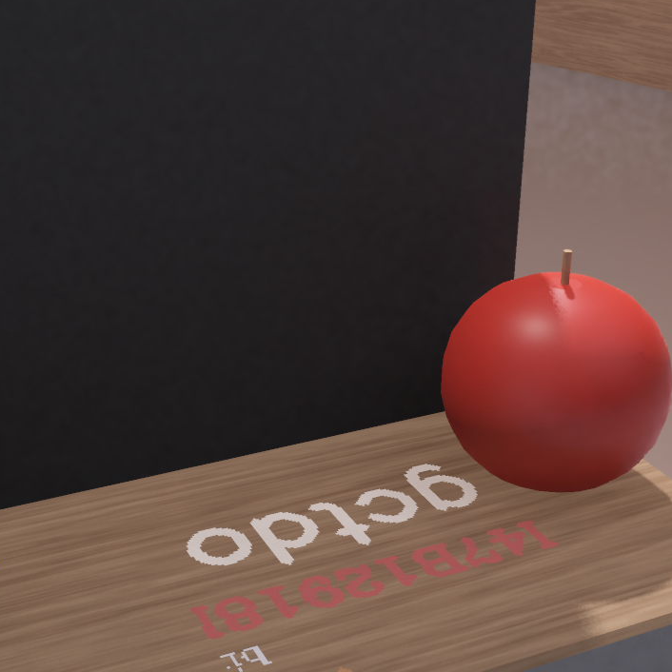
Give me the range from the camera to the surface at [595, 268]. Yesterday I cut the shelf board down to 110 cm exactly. 231.2 cm.
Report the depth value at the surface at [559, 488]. 37.7 cm.
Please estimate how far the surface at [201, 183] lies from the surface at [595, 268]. 200.9 cm.
